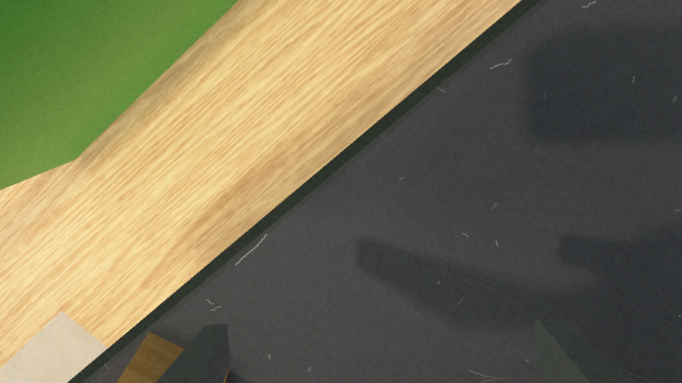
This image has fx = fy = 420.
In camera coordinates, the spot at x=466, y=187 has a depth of 181 millimeters.
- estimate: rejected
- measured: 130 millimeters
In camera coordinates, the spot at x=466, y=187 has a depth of 130 millimeters.
